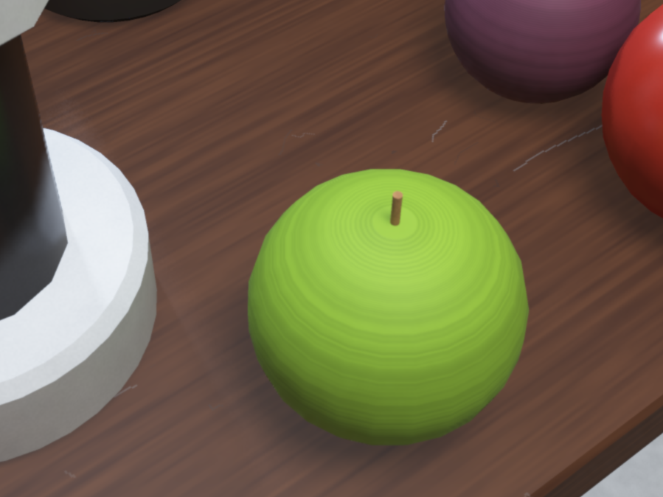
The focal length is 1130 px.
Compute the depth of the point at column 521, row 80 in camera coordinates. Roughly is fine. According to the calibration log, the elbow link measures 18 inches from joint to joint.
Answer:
15 inches
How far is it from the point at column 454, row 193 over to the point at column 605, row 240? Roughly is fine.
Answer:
4 inches
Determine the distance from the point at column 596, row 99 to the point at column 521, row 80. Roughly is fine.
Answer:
2 inches
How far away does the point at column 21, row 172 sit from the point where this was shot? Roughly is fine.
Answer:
11 inches
